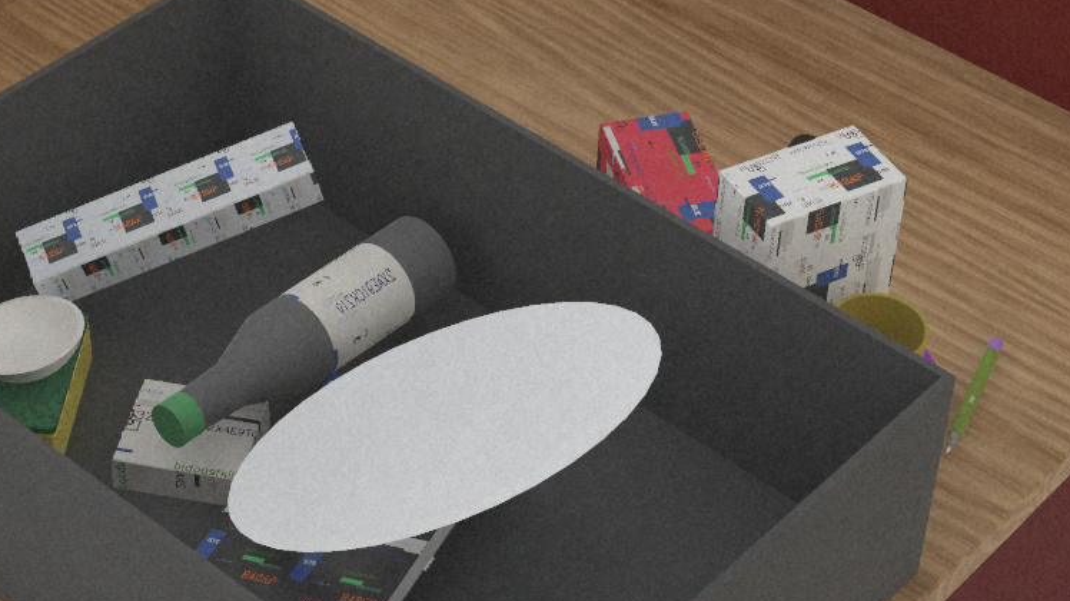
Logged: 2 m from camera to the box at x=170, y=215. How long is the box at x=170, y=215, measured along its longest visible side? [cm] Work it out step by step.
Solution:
Distance from the camera ≈ 200.0 cm (given)
Edge pixels: (30, 271), (307, 160)
Apparent size = sqrt((307 - 30)^2 + (271 - 160)^2) = 298 px
Focal length ≈ 2700 px
Physical size = distance from the camera * apparent size / focal length = 200.0 * 298 / 2700 = 22.1 cm
